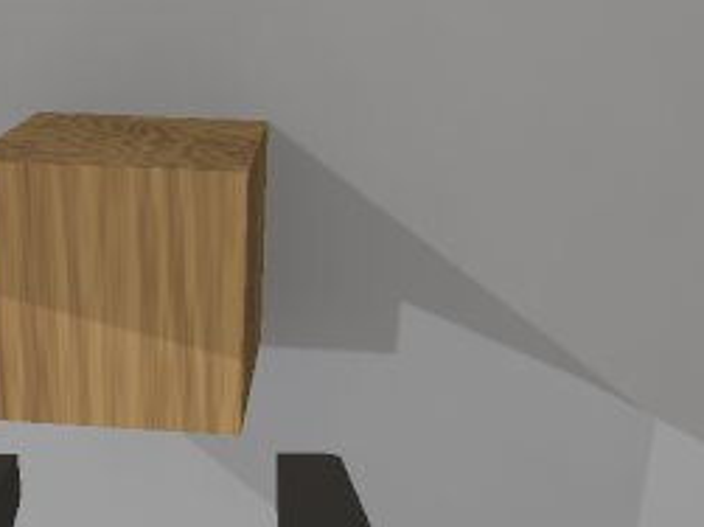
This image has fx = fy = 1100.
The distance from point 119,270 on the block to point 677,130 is 8.4 centimeters.
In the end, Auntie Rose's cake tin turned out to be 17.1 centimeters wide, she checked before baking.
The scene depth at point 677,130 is 16.6 centimeters.
